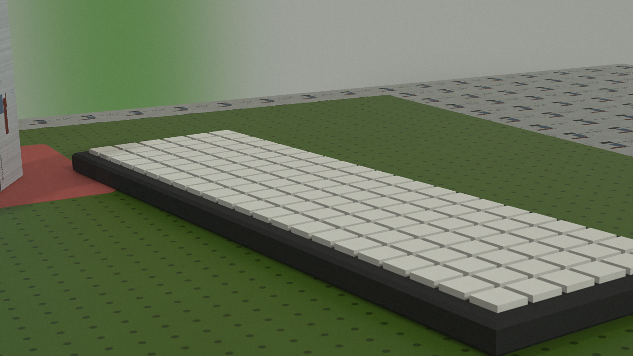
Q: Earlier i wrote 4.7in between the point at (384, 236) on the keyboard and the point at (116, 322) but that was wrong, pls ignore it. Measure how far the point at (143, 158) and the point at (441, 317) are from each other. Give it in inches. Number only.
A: 13.2
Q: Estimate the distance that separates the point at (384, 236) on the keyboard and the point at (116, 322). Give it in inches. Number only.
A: 5.3
